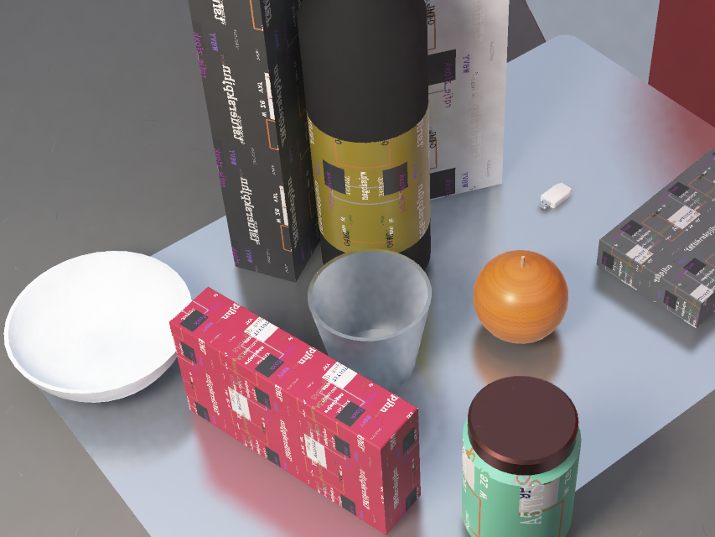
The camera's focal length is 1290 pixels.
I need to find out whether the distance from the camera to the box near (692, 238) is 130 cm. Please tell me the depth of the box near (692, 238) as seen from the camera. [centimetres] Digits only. 98.9
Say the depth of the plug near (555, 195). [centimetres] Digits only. 106.3
